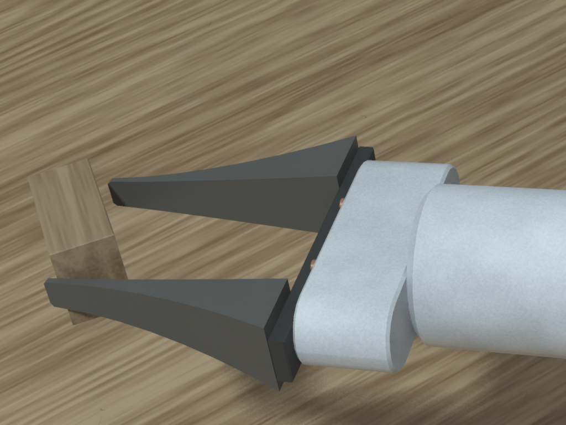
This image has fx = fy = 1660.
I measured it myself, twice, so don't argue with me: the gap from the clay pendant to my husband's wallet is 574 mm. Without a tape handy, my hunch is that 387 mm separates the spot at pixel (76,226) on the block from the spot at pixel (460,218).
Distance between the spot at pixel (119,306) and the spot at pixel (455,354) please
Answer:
It's about 298 mm.
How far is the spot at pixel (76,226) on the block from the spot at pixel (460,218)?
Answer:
142 mm or so.
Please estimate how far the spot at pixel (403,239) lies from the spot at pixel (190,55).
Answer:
429 mm
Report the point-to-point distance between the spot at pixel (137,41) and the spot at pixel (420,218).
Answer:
458 mm or so.
